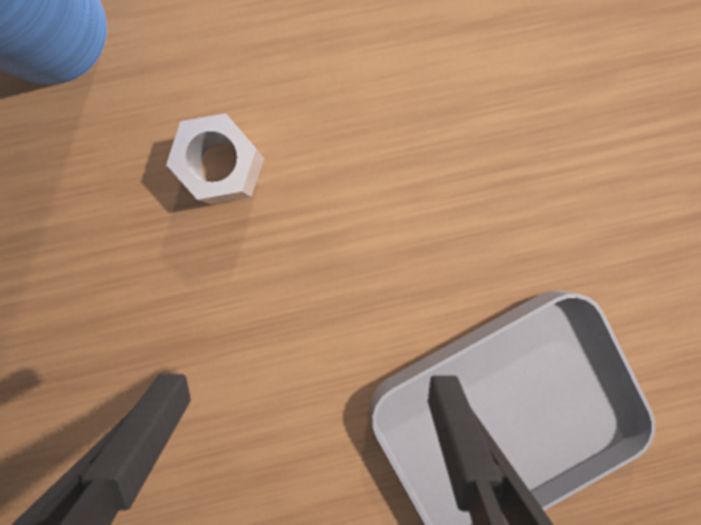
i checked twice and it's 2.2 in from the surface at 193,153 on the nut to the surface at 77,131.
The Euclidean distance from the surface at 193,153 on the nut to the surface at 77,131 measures 2.2 in.
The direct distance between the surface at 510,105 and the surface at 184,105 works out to 5.9 in.
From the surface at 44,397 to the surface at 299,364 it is 4.6 in.
